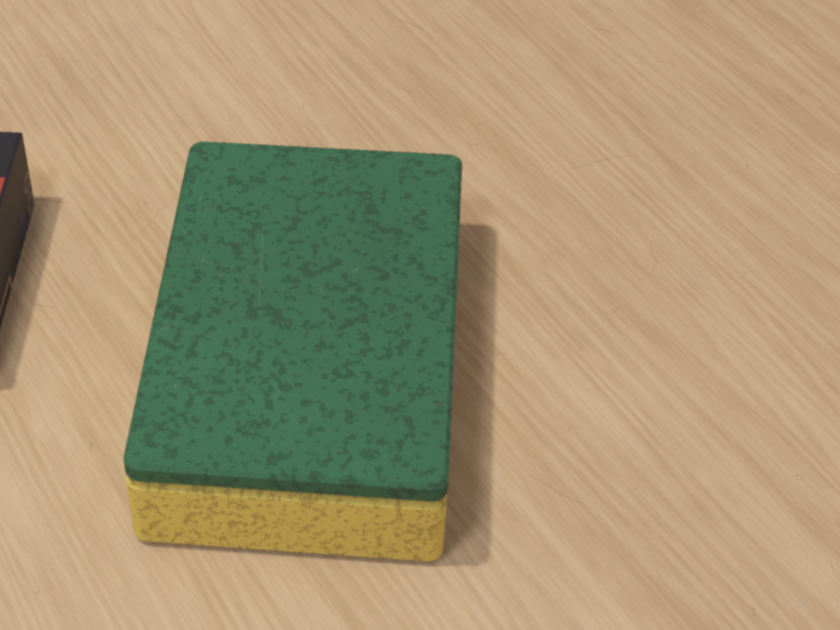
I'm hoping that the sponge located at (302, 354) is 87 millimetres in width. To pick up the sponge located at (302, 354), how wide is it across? 70 millimetres wide.
